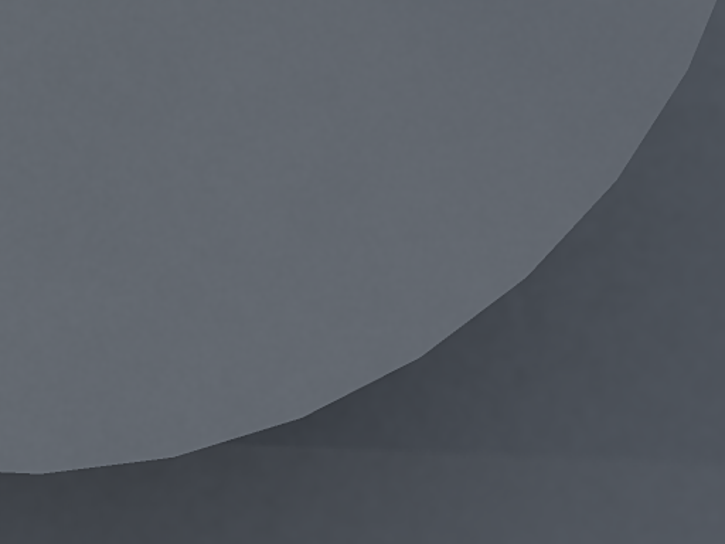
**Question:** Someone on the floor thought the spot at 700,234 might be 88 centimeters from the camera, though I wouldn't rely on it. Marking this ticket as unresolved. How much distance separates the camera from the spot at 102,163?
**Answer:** 80.1 centimeters.

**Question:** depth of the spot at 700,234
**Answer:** 92.6 centimeters.

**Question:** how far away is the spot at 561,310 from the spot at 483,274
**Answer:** 12.5 centimeters.

